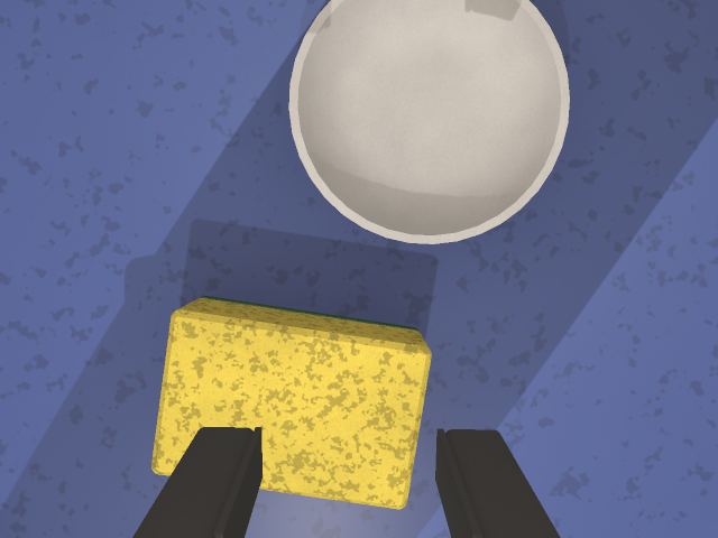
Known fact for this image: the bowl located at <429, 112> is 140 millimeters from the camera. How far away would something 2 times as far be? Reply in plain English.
That comes to 280 millimeters.
